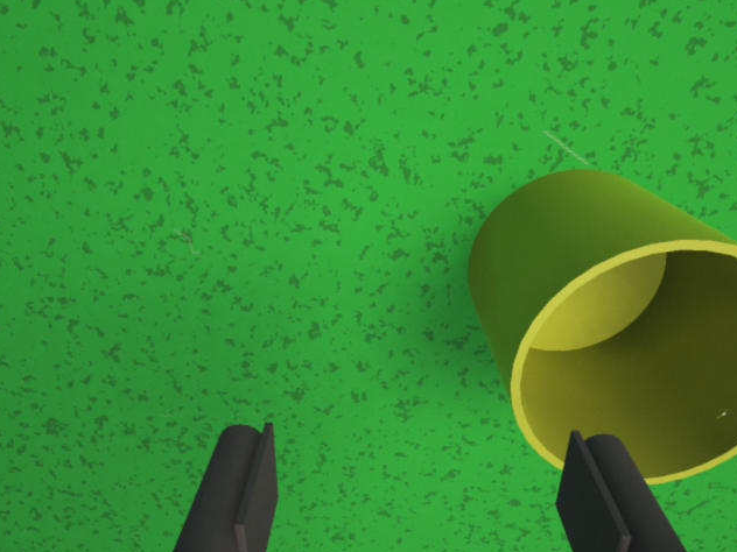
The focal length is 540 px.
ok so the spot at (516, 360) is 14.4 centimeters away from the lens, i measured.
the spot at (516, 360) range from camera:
14.4 centimeters.
